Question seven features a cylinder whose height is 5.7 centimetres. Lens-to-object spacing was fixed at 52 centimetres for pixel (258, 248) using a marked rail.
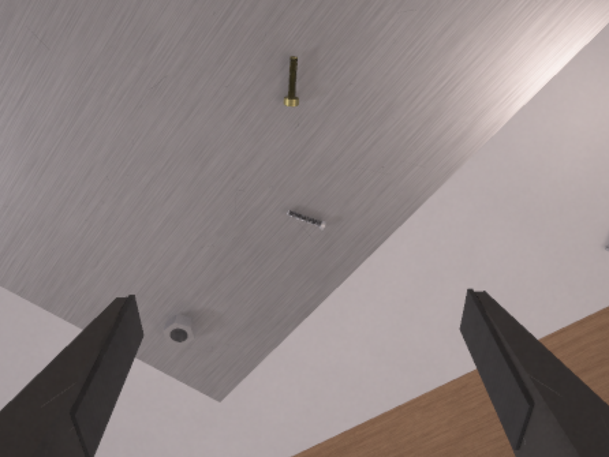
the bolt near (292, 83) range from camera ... 42.9 centimetres
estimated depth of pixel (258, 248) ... 52 centimetres
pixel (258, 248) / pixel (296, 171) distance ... 10 centimetres
